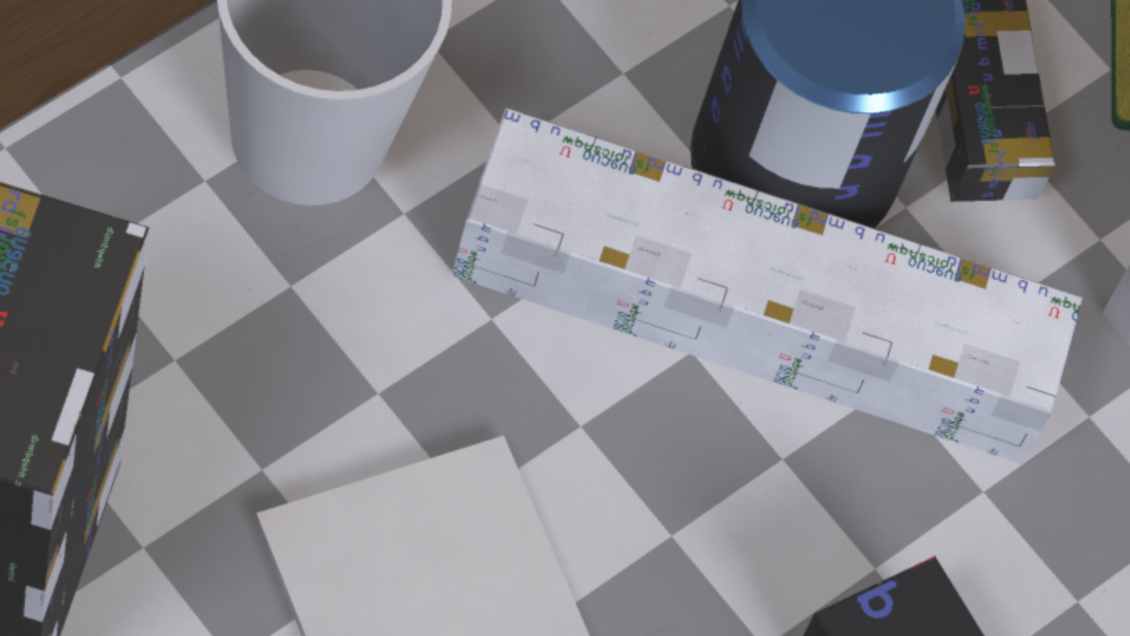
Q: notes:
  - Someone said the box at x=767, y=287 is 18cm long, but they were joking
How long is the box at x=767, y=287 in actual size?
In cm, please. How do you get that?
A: Depth ≈ 145.9 cm
Opposite edges: (476, 190), (1059, 382)
Span in the image = √((1059 - 476)² + (382 - 190)²) = 614 px
Focal length ≈ 4390 px
True span = depth × span in the image / focal length = 145.9 × 614 / 4390 = 20.4 cm
